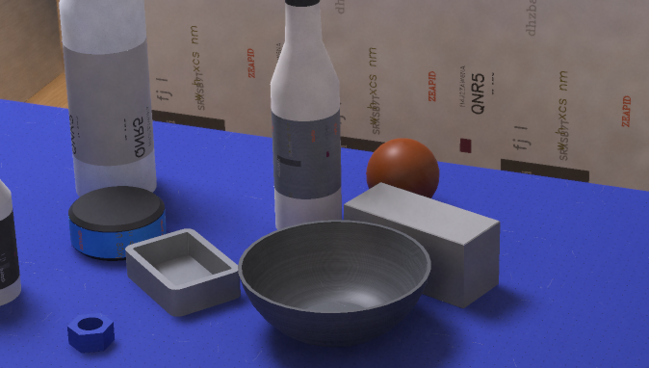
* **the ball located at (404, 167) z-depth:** 5 ft
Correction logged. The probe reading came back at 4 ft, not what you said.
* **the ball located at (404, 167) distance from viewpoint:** 4 ft
